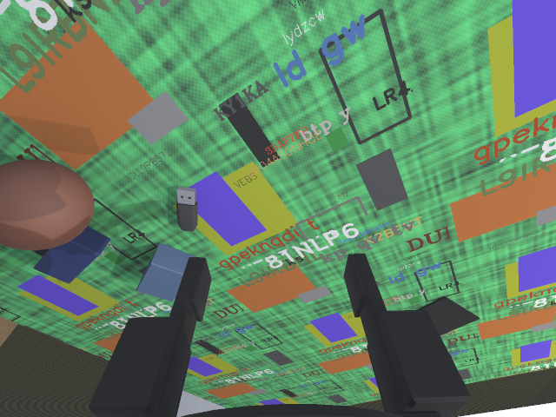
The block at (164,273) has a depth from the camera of 21 cm.
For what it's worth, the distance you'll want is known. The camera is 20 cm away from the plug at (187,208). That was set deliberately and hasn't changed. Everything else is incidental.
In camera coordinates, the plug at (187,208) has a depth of 20 cm.
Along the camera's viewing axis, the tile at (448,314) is 31 cm out.
